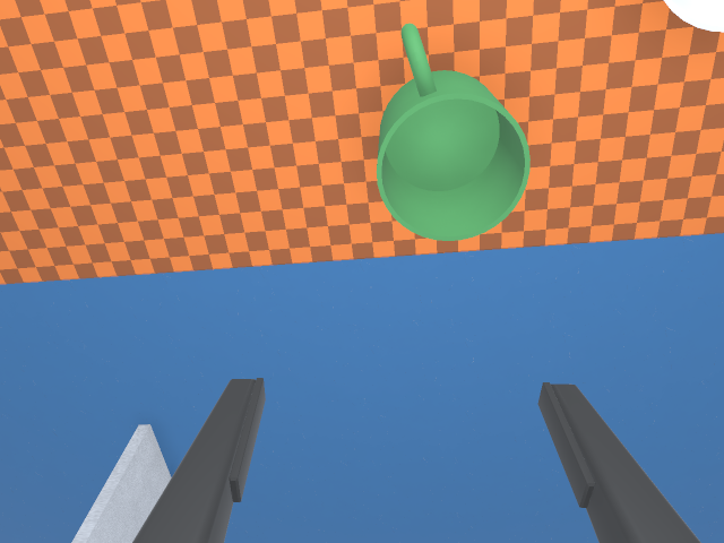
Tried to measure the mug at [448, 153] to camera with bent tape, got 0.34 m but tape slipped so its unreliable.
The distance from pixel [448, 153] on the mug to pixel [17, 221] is 0.349 m.
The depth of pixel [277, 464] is 1.574 m.
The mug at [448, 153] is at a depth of 0.384 m.
